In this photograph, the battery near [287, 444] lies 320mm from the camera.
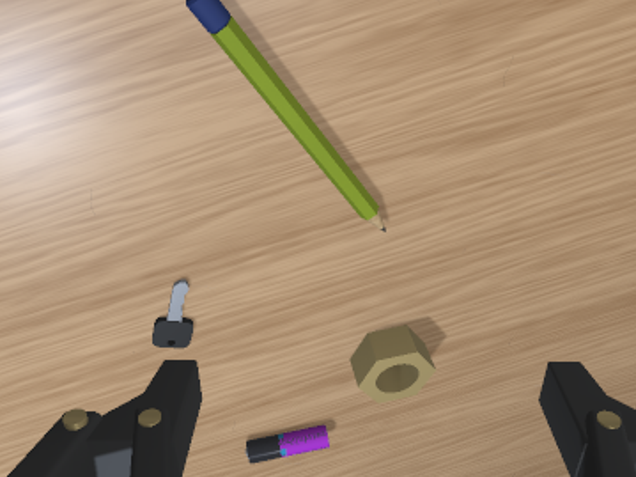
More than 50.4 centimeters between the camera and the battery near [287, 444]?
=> nope
